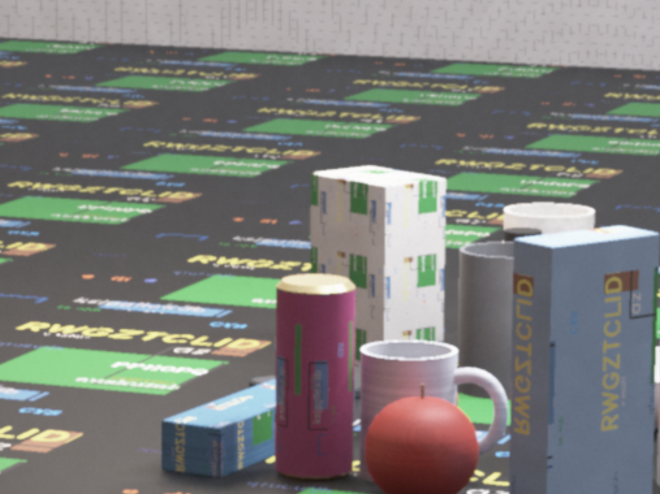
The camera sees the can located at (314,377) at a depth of 6.9ft.
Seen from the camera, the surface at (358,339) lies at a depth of 8.2ft.
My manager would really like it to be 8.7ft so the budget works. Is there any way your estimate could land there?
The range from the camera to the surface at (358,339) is 8.2ft.
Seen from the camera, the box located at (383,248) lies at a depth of 8.1ft.
